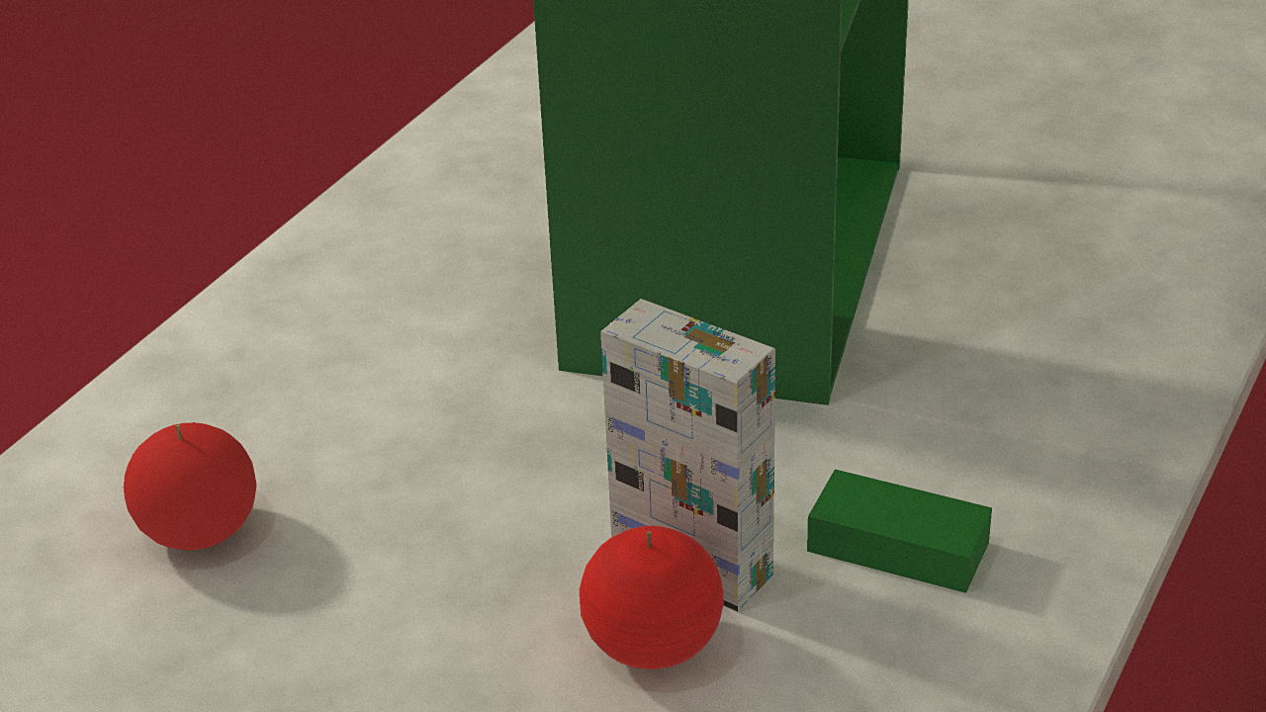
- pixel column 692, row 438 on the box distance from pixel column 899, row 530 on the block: 6 inches.
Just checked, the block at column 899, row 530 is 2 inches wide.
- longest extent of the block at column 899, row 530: 4 inches.
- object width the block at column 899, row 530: 2 inches.
